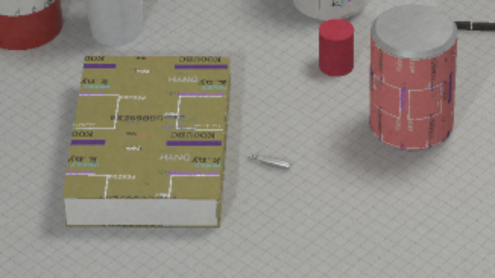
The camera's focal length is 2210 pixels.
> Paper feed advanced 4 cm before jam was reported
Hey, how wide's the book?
It measures about 13 cm.
